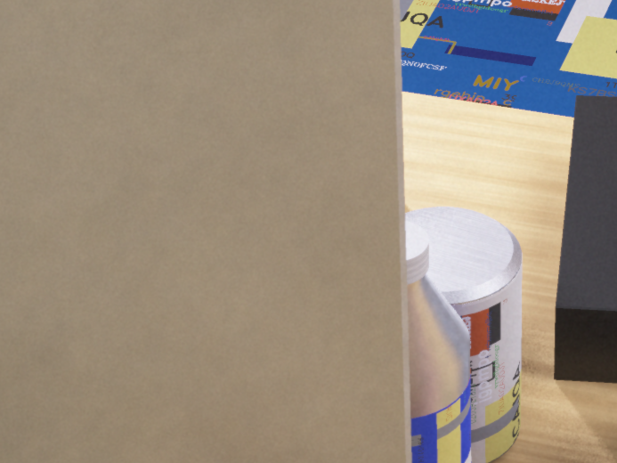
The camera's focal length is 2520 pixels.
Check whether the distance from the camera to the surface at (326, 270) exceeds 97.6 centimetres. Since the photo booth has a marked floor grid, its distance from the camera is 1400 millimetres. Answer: yes
